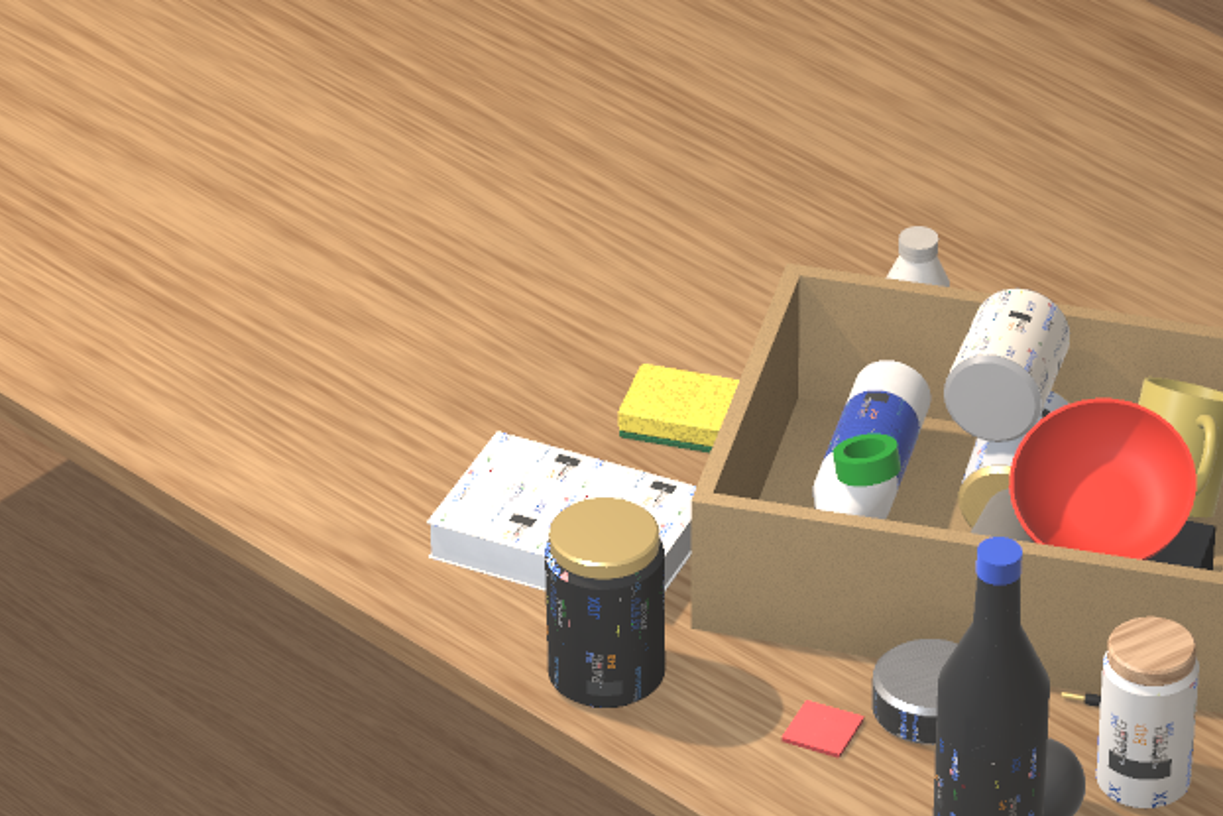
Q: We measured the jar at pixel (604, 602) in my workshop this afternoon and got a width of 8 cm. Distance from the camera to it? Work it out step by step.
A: Real size = 8.0 cm (from the question)
Edge pixels: (547, 602), (663, 602)
Size in pixels = 663 - 547 = 116 px
Focal length: about 5460 px
Distance = focal length * real size / size in pixels = 5460 * 8.0 / 116 = 376.6 cm
